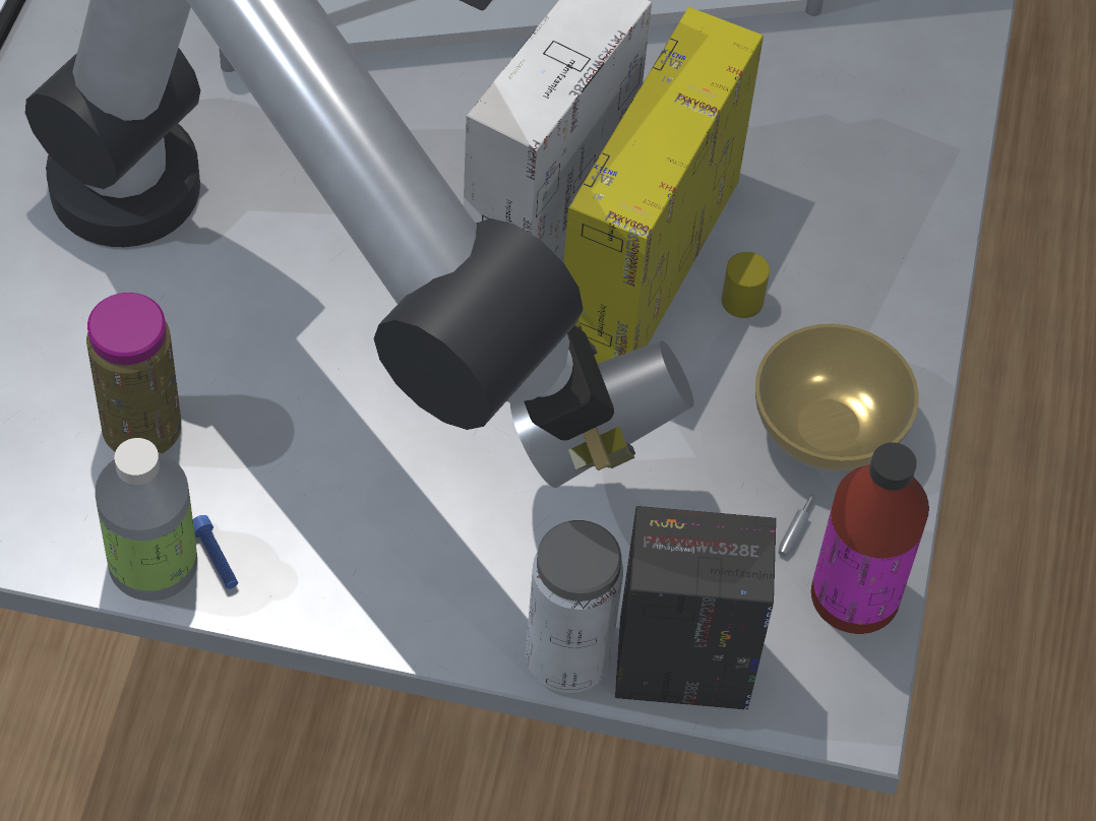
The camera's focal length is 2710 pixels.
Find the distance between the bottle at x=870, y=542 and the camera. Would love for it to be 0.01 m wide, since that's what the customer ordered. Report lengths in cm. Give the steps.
Real size ≈ 6.3 cm
Edge pixels: (828, 524), (916, 551)
Size in pixels = √((916 − 828)² + (551 − 524)²) = 92 px
Distance from the camera = focal length × real size / size in pixels = 2710 × 6.3 / 92 = 185.6 cm
